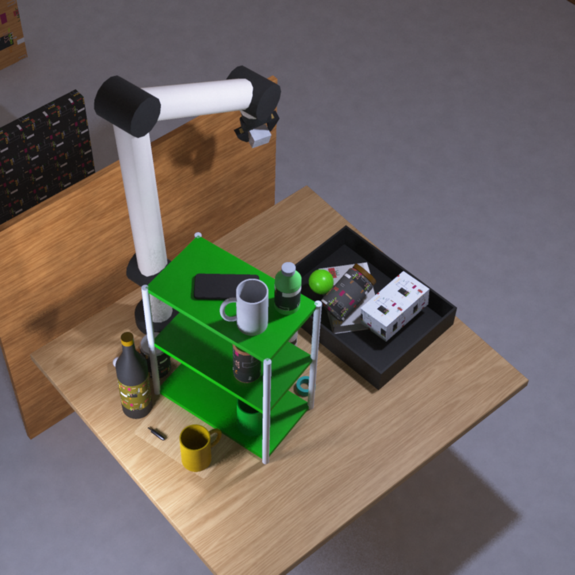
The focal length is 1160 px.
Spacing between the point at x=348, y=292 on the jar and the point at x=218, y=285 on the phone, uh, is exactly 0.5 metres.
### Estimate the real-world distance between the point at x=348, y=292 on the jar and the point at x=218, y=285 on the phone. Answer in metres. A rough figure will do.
0.5

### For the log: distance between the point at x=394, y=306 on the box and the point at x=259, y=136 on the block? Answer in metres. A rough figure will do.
0.6

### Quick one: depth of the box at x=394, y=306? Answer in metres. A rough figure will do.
3

